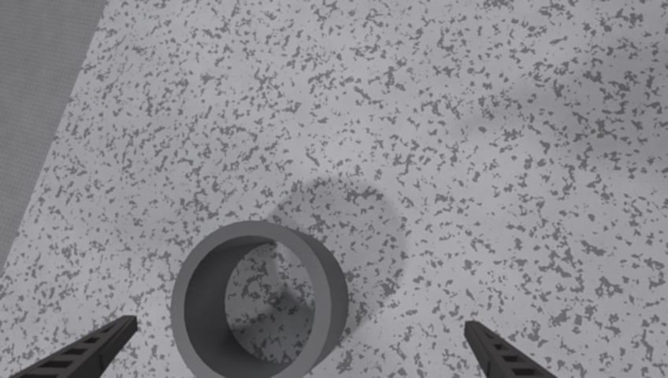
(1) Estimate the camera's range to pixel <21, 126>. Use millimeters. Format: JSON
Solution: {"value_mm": 1334}
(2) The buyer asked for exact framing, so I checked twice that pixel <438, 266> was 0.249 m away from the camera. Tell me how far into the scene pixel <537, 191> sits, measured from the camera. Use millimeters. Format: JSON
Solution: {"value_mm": 245}
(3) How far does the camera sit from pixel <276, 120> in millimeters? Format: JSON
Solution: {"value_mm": 293}
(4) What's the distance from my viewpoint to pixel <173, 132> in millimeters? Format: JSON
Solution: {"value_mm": 310}
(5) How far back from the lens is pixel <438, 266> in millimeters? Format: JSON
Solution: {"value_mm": 249}
